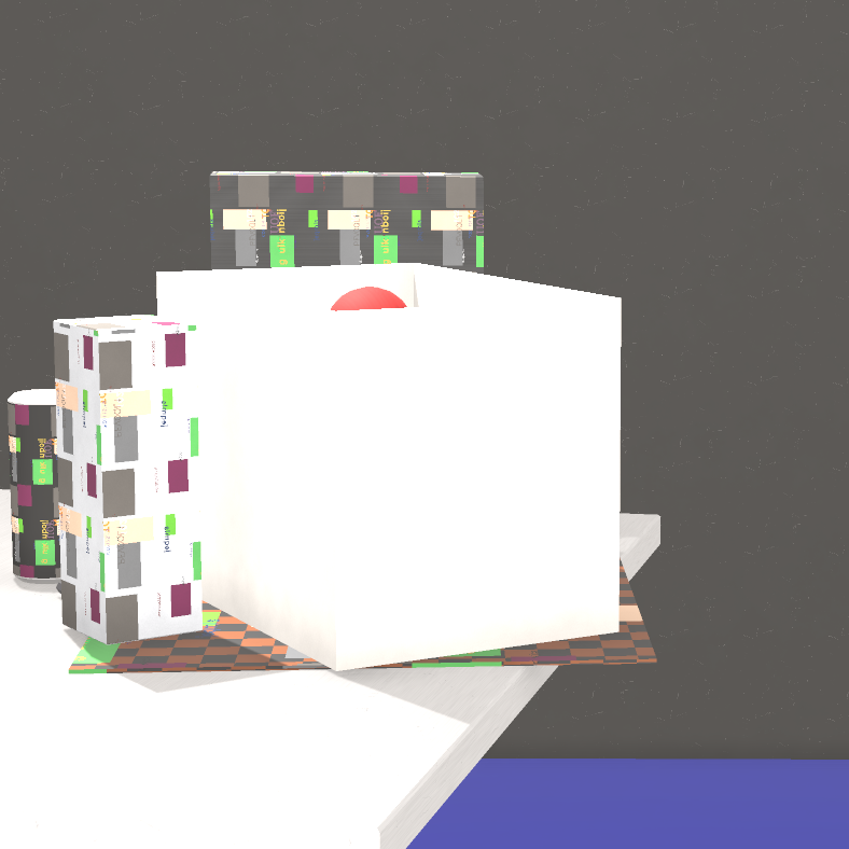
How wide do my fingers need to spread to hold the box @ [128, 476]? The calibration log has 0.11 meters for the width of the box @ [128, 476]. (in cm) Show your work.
Physical size ≈ 11.0 cm (as stated)
No estimate is needed, so the answer is 11.0 cm.
